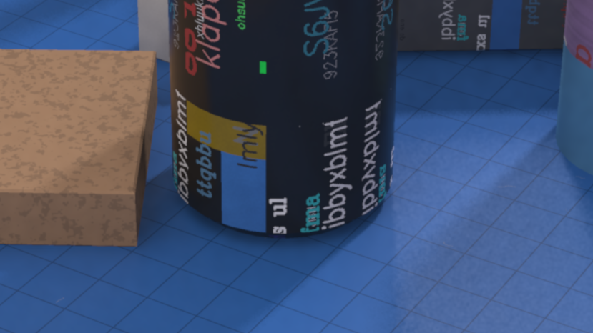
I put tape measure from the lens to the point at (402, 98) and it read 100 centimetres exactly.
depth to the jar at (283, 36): 84 centimetres
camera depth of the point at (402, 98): 100 centimetres
